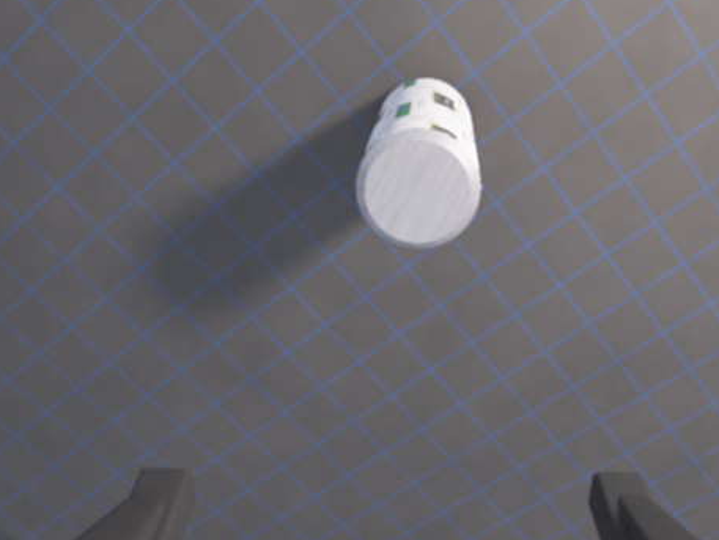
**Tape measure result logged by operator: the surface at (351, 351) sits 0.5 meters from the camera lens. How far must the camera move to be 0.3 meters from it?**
Going by the figure you gave, it's 0.2 meters.

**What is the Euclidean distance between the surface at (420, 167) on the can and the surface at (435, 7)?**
0.145 meters

